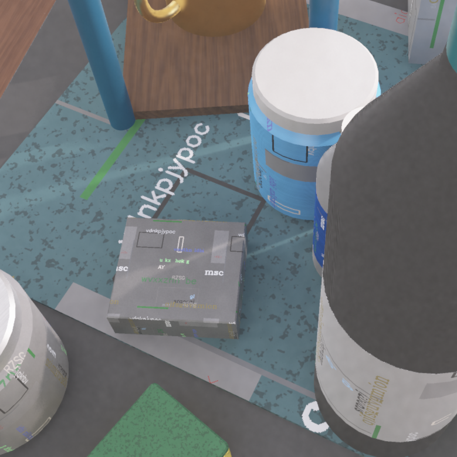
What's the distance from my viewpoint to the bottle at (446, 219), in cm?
about 21.3 cm
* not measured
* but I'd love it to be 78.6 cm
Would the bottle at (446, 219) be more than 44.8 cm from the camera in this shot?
nope
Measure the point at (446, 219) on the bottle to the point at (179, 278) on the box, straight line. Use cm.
about 27 cm
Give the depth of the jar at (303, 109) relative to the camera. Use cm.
about 41.5 cm
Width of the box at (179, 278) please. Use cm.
about 8.1 cm
